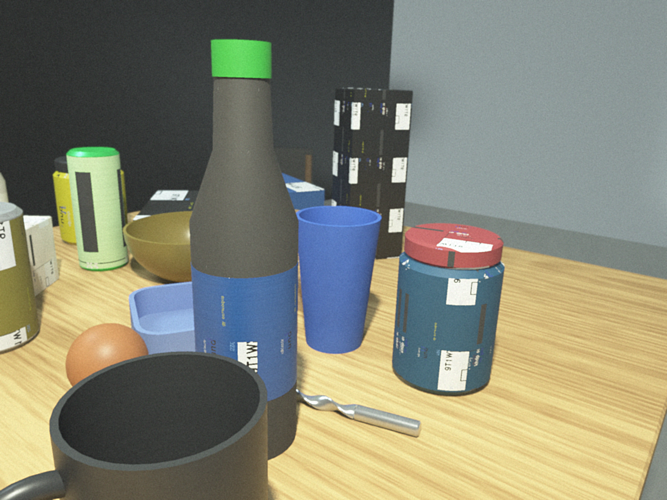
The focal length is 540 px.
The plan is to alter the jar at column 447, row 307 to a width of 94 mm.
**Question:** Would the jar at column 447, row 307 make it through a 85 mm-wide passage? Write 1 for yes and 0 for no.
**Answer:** 1

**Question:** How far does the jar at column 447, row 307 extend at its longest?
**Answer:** 124 mm.

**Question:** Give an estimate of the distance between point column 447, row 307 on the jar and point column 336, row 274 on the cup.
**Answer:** 93 mm.

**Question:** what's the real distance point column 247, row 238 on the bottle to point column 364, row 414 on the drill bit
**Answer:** 151 mm.

